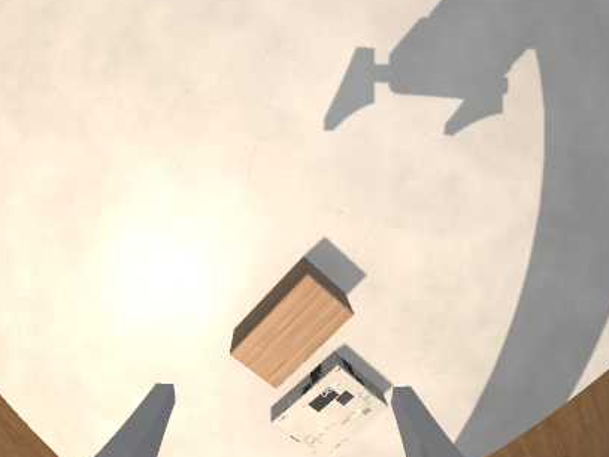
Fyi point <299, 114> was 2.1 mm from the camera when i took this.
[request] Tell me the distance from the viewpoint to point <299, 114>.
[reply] It looks closer to 335 mm, so I'd double-check that 2.1 mm.
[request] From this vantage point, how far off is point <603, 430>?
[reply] 1452 mm
